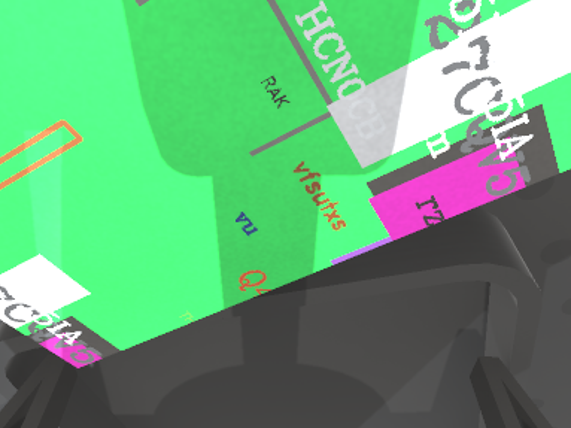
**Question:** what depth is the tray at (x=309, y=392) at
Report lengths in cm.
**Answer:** The z-distance from the camera to the tray at (x=309, y=392) is 14.8 centimeters.

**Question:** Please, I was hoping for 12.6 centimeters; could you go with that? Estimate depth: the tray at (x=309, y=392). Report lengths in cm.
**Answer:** The range from the camera to the tray at (x=309, y=392) is 14.8 centimeters.

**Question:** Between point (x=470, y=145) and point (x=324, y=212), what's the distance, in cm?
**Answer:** The vector from point (x=470, y=145) to point (x=324, y=212) has a length of 2.1 centimeters.

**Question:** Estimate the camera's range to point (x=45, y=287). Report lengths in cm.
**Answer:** Along the camera's viewing axis, point (x=45, y=287) is 7.6 centimeters out.

